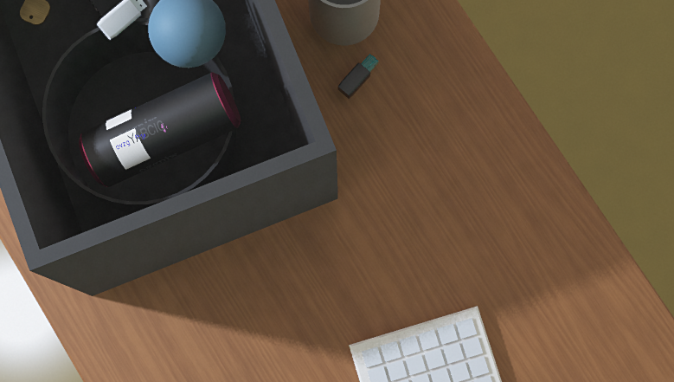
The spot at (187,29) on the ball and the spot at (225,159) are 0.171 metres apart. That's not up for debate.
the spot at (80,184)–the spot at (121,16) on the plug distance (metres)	0.186
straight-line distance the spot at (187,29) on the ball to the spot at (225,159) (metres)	0.171
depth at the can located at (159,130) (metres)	1.151
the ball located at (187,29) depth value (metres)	1.139
